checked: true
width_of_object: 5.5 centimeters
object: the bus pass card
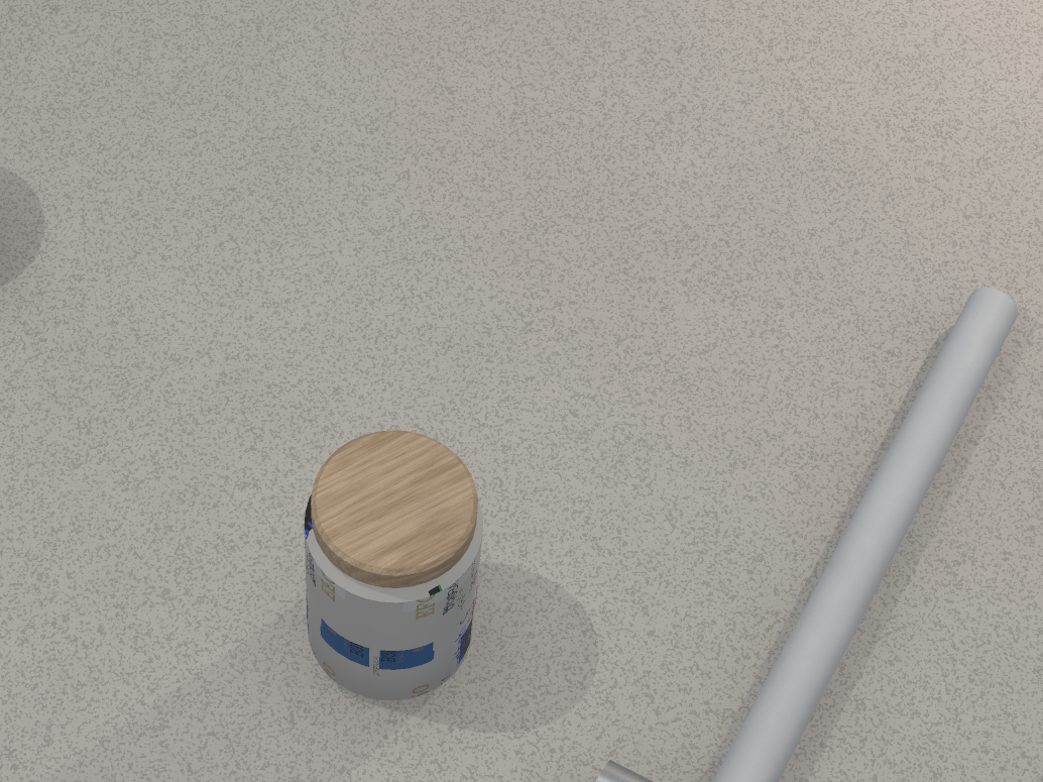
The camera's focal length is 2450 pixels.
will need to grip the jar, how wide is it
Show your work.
Distance ≈ 101.7 cm
Opposite edges: (306, 565), (478, 565)
Size in the image = 478 - 306 = 172 px
Actual size = distance * size in the image / focal length = 101.7 * 172 / 2450 = 7.1 cm
